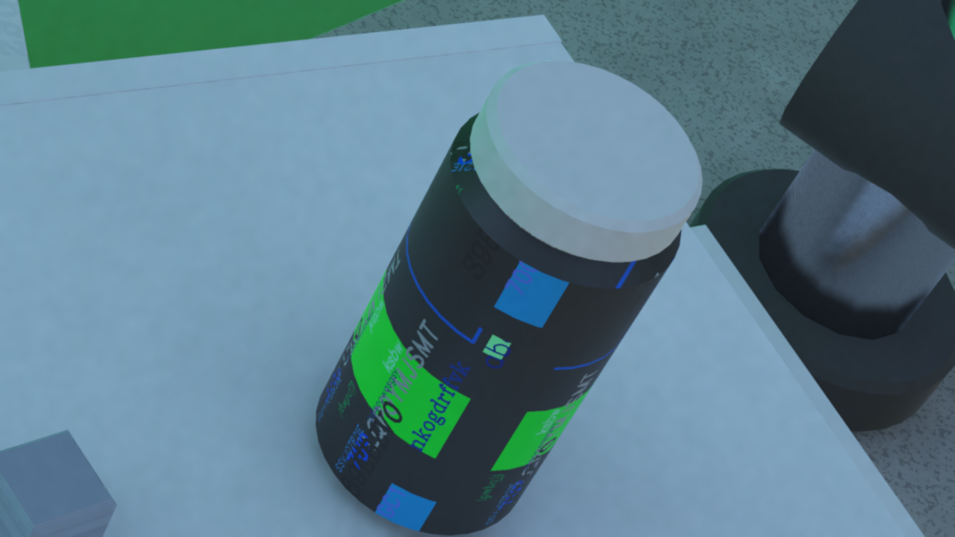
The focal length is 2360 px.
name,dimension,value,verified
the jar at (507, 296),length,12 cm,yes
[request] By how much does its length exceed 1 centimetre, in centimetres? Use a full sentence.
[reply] It works out to 11 centimetres.
